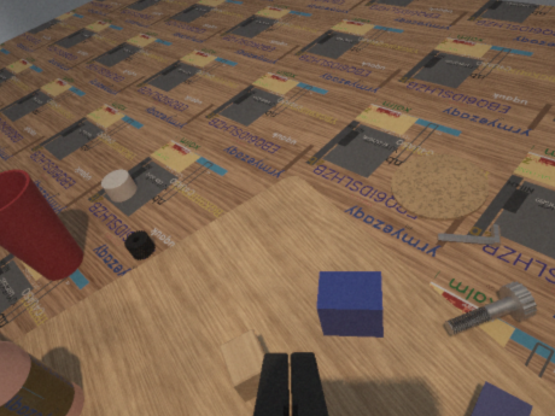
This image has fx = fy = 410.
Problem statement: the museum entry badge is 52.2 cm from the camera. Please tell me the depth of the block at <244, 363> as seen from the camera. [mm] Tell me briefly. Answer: 303 millimetres, roughly.
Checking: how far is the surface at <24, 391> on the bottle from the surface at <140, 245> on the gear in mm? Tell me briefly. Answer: approx 172 millimetres
